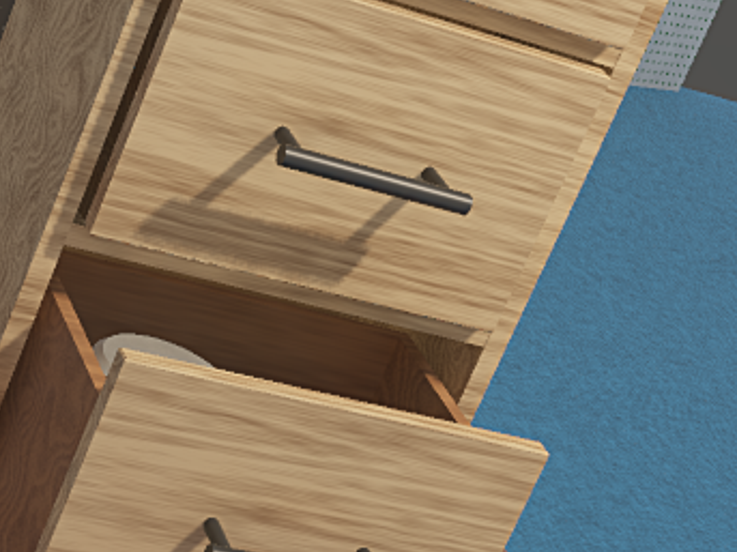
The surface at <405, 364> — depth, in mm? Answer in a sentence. Measured from the camera, the surface at <405, 364> is 1382 mm away.
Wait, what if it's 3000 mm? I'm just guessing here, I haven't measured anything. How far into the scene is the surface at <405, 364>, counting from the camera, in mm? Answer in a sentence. The depth of the surface at <405, 364> is 1382 mm.
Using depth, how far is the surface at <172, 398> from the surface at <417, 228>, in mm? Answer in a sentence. The vector from the surface at <172, 398> to the surface at <417, 228> has a length of 179 mm.
